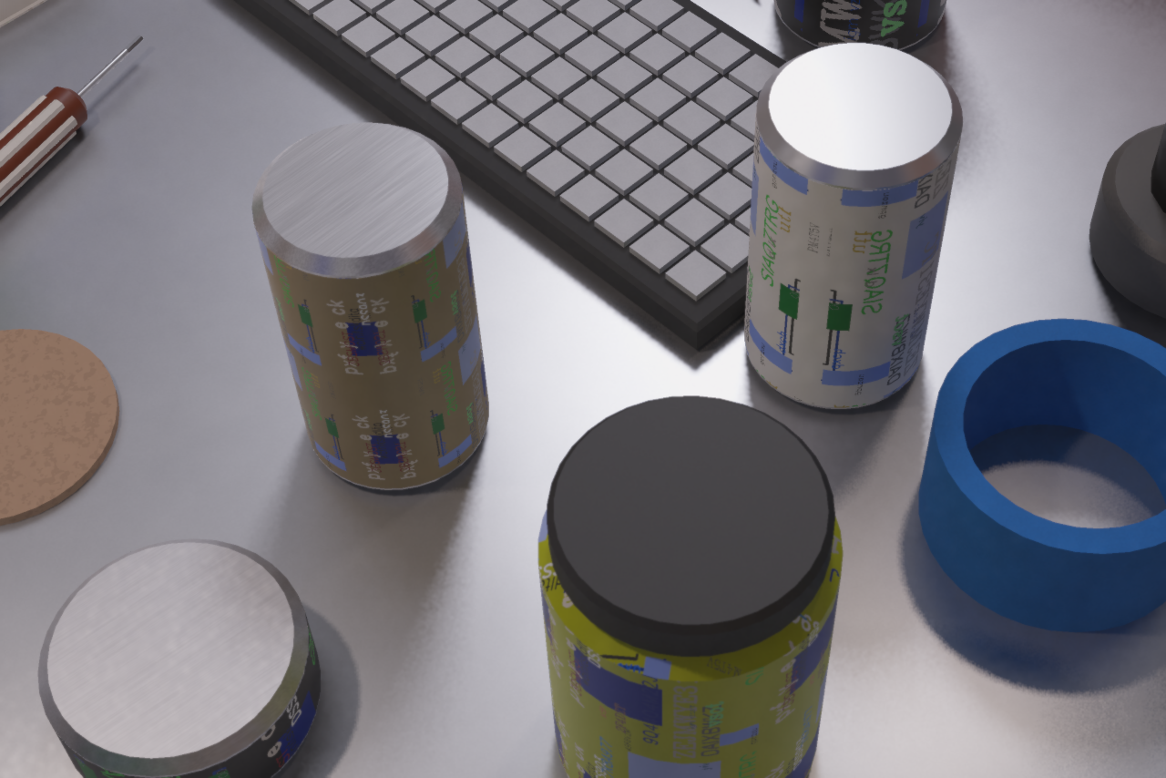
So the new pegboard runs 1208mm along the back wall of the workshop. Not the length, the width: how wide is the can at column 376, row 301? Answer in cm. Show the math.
Distance from the camera: about 60.4 cm
Opposite edges: (281, 330), (474, 282)
Apparent size = sqrt((474 - 281)^2 + (330 - 282)^2) = 199 px
Focal length: about 1860 px
True size = distance from the camera * apparent size / focal length = 60.4 * 199 / 1860 = 6.5 cm
